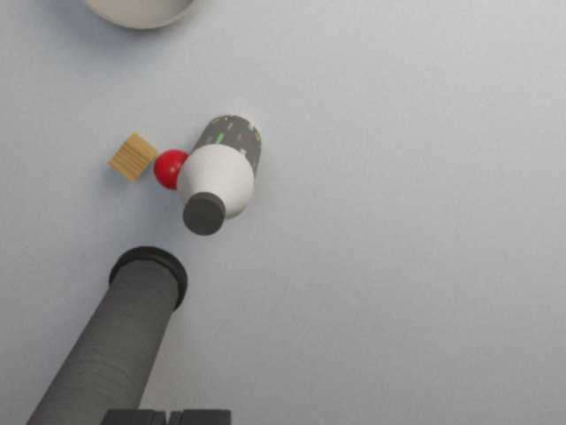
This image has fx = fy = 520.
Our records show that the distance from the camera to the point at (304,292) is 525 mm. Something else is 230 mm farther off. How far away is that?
755 mm

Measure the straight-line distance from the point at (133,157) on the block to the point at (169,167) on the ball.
33 mm

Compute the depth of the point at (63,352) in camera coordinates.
566 mm

